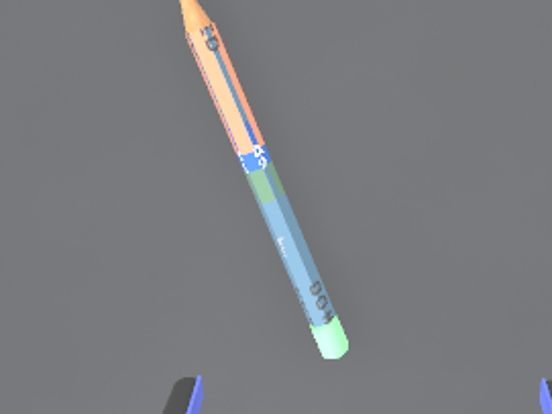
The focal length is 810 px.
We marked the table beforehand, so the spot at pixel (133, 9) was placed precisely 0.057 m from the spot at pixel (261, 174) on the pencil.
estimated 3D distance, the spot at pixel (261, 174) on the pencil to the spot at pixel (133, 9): 0.057 m
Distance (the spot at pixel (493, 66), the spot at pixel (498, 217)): 0.046 m
